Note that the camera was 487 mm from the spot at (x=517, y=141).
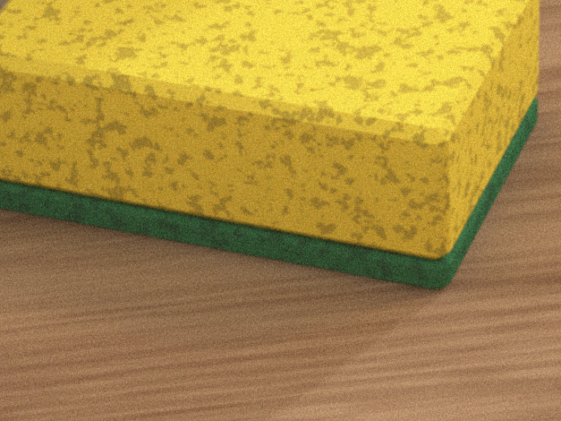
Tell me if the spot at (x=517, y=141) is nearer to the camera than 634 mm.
yes
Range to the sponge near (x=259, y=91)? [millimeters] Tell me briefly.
The depth of the sponge near (x=259, y=91) is 461 mm.
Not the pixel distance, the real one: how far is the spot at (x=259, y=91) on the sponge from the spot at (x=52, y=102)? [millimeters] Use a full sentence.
Between the spot at (x=259, y=91) on the sponge and the spot at (x=52, y=102), the distance is 28 mm.
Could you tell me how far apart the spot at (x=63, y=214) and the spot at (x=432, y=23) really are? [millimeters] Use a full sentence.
A straight line from the spot at (x=63, y=214) to the spot at (x=432, y=23) would be 54 mm long.
